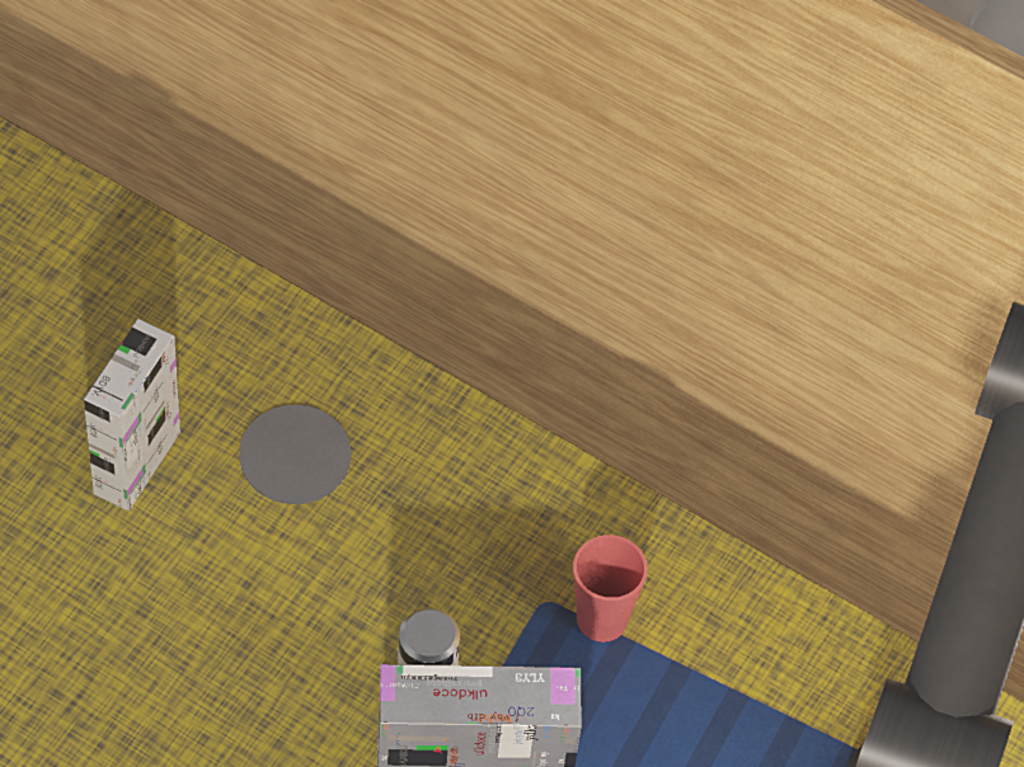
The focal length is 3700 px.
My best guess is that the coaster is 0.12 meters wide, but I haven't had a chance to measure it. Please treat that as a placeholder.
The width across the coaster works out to 0.1 meters.
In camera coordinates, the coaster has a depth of 3.45 meters.
